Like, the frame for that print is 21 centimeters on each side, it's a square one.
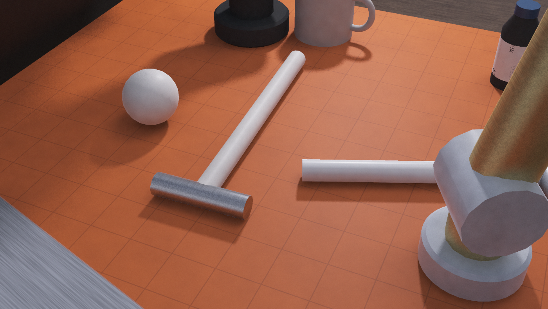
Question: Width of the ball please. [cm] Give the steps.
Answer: Depth ≈ 78.9 cm
Opposite edges: (130, 116), (170, 77)
Size in pixels = √((170 − 130)² + (116 − 77)²) = 56 px
Focal length ≈ 640 px
True size = depth × size in pixels ÷ focal length = 78.9 × 56 ÷ 640 = 6.9 cm
